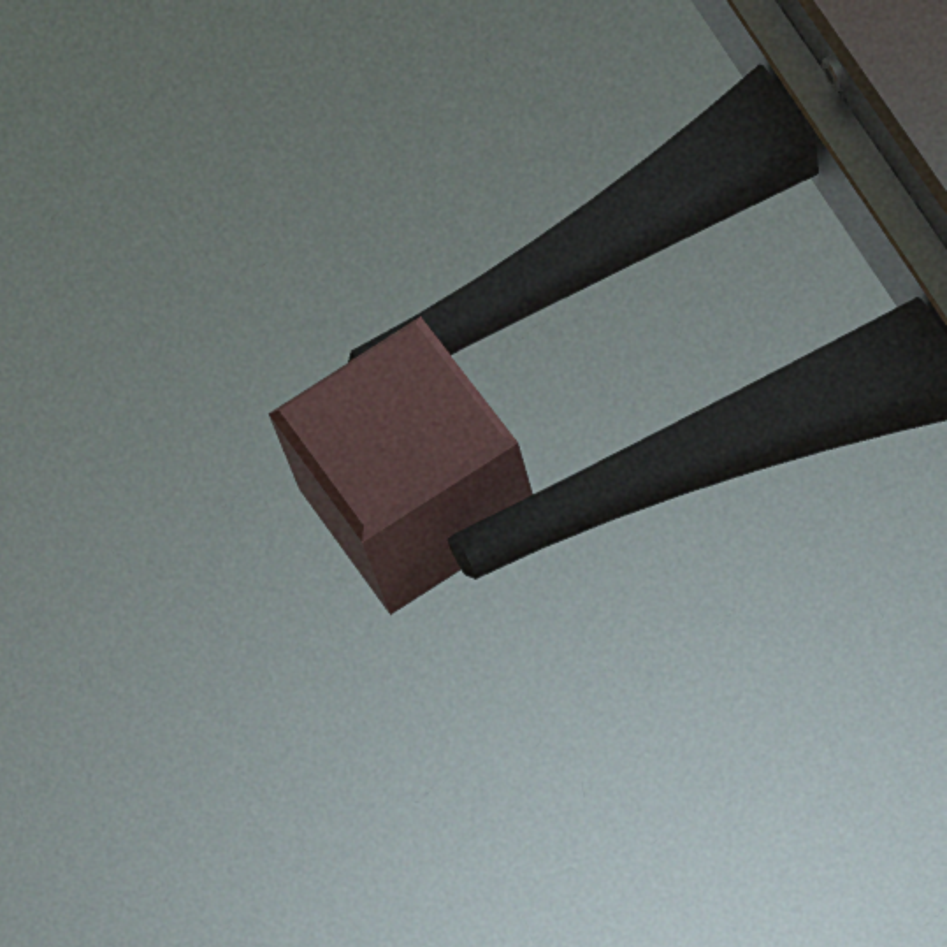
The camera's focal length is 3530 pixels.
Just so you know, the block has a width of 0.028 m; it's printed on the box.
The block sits 0.472 m from the camera.
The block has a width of 0.028 m.
